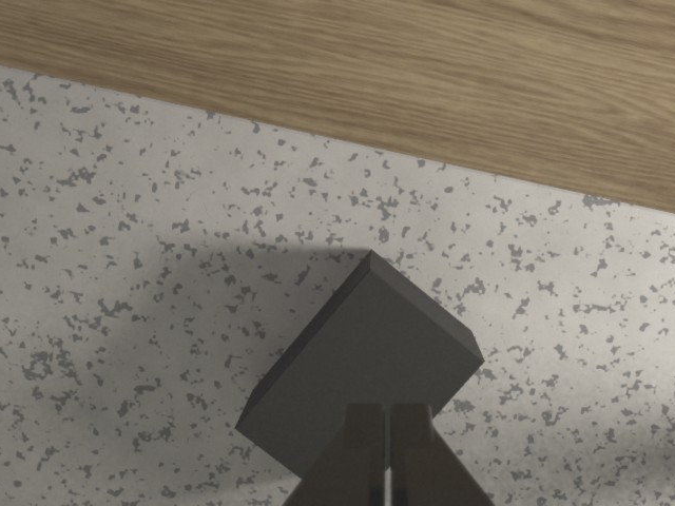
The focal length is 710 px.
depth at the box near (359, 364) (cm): 44.3
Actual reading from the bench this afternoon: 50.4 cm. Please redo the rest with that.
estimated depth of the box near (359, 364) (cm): 50.4
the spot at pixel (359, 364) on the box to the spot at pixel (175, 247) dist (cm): 18.3
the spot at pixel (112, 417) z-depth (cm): 60.6
